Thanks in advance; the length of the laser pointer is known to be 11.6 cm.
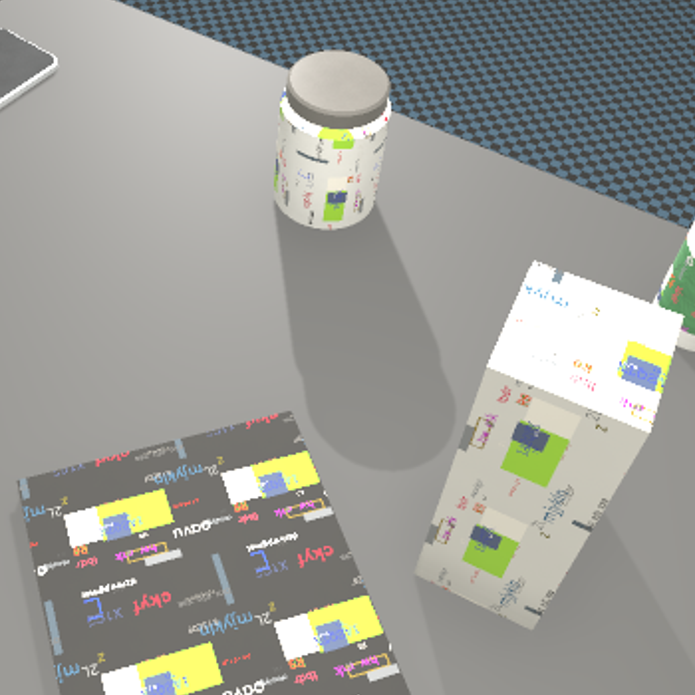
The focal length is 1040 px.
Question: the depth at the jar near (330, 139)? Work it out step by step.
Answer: True span: about 12.1 cm
Opposite edges: (325, 226), (340, 50)
Span in pixels = sqrt((340 - 325)^2 + (226 - 50)^2) = 177 px
Depth = focal length * true span / span in pixels = 1040 * 12.1 / 177 = 71.1 cm
